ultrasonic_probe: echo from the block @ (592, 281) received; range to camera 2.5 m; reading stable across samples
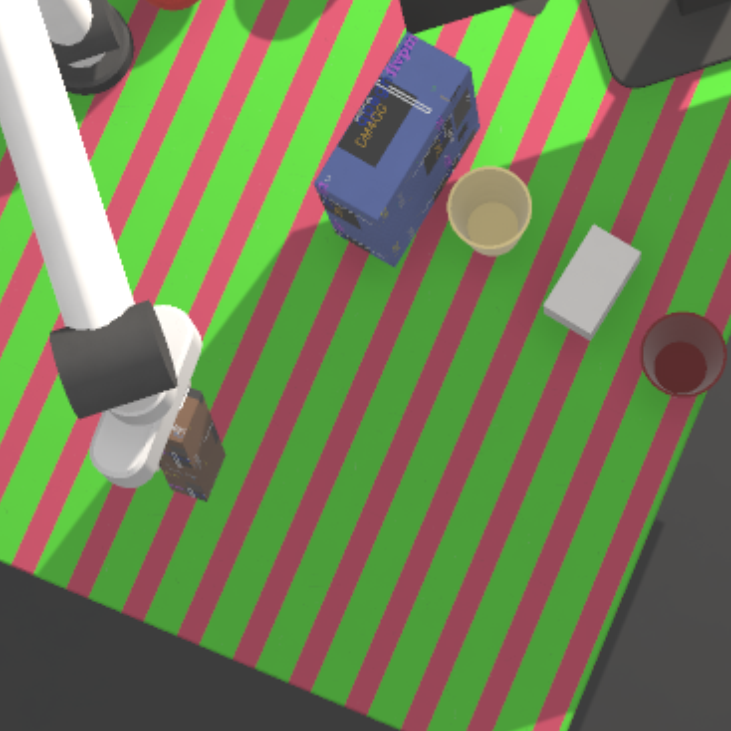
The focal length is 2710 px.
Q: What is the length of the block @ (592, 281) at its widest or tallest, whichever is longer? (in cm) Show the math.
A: Distance from the camera = 250.0 cm, as given
Opposite edges: (565, 326), (618, 239)
Span in the image = sqrt((618 - 565)^2 + (326 - 239)^2) = 102 px
Physical span = distance from the camera * span in the image / focal length = 250.0 * 102 / 2710 = 9.4 cm
